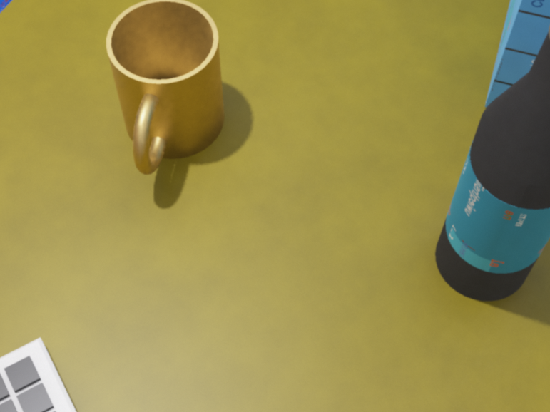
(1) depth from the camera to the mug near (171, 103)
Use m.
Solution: Around 0.551 m
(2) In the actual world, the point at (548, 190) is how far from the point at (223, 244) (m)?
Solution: Around 0.219 m
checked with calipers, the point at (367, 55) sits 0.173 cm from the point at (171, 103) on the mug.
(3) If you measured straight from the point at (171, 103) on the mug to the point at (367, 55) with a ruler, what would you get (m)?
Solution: About 0.173 m, going by the photo. Is 0.173 cm a typo?
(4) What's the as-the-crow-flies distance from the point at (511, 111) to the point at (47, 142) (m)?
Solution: Around 0.33 m
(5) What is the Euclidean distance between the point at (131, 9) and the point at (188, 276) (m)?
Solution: Around 0.175 m
